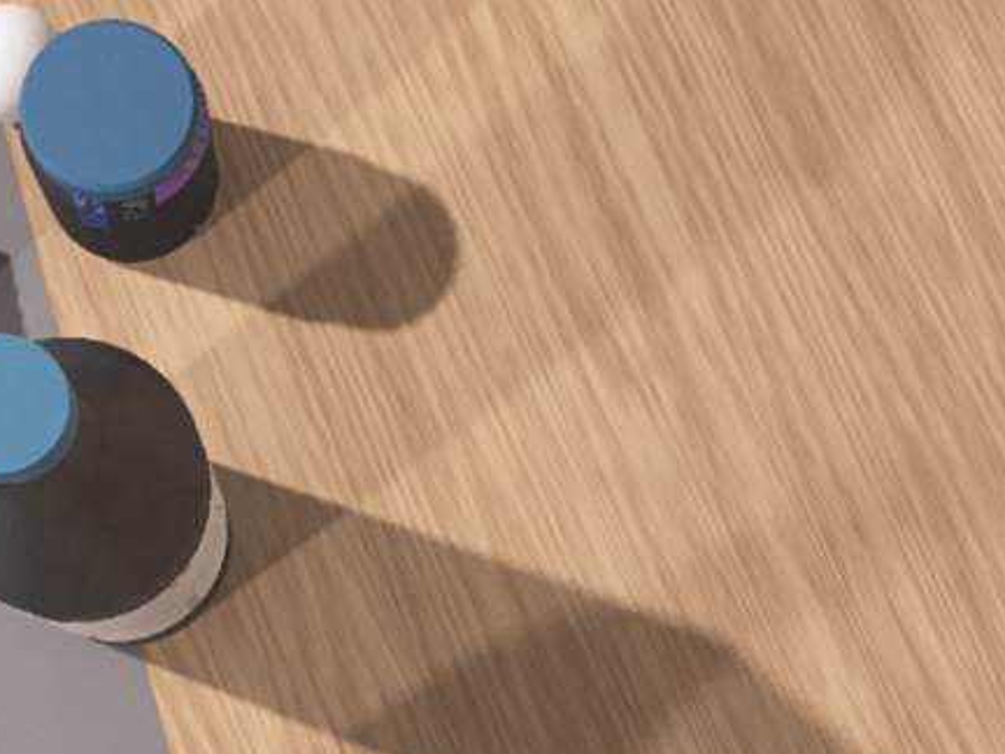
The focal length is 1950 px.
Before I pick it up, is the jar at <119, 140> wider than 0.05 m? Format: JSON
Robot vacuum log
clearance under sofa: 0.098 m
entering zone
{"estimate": true}
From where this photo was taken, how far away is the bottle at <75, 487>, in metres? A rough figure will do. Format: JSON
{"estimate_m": 0.46}
